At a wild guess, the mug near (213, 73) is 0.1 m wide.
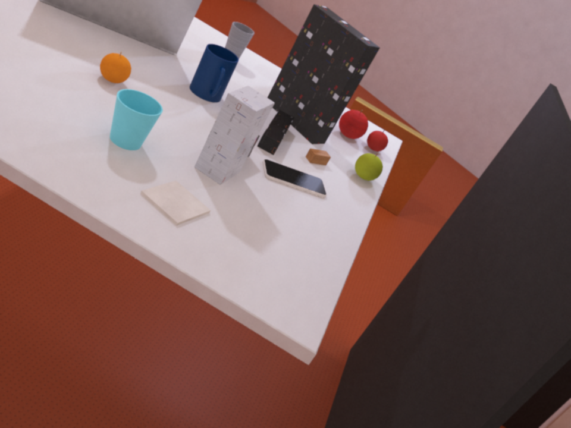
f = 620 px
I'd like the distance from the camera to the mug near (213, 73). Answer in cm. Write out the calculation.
Real size ~ 8.1 cm
Edge pixels: (198, 66), (229, 80)
Apparent size = sqrt((229 - 198)**2 + (80 - 66)**2) = 34 px
Distance from the camera = focal length * real size / apparent size = 620 * 8.1 / 34 = 147.7 cm
